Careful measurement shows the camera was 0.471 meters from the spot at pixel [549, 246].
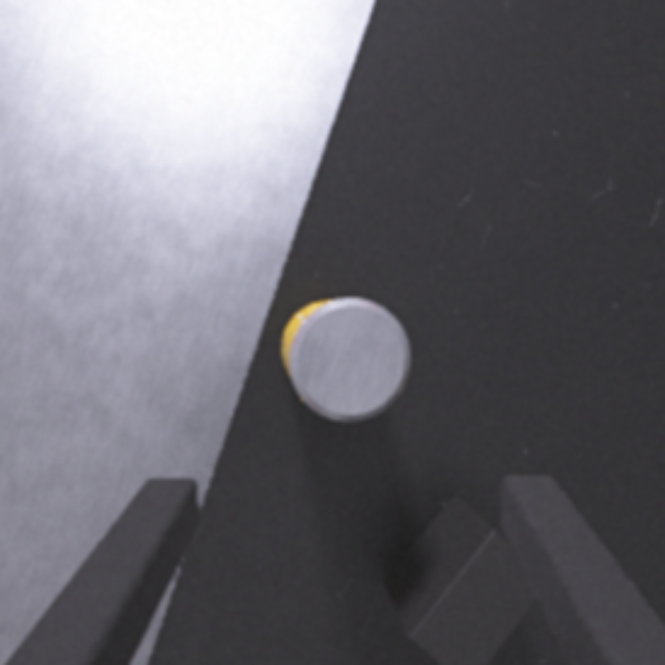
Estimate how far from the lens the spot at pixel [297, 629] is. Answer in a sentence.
Along the camera's viewing axis, the spot at pixel [297, 629] is 0.46 meters out.
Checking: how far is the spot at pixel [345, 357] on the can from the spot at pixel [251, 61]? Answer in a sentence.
The segment joining the spot at pixel [345, 357] on the can and the spot at pixel [251, 61] has a length of 0.979 meters.
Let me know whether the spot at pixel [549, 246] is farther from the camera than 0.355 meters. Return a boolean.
true
